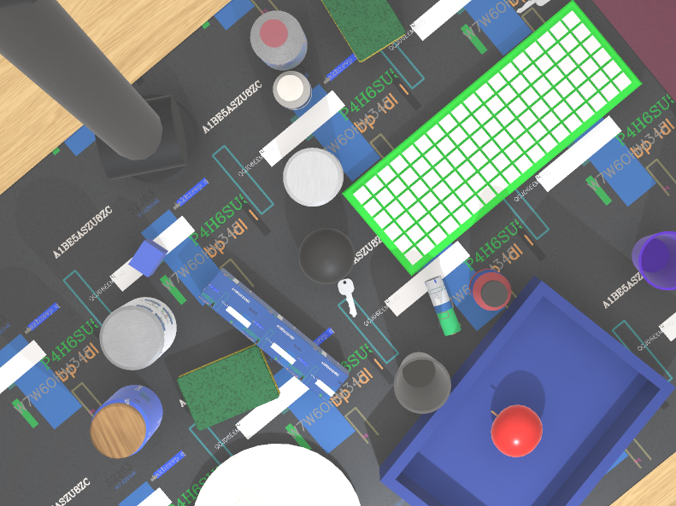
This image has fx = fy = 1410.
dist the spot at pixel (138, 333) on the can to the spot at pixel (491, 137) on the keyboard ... 475 mm
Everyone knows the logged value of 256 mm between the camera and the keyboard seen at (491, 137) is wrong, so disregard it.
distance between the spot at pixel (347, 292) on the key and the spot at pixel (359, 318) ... 36 mm
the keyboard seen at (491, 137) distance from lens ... 1680 mm
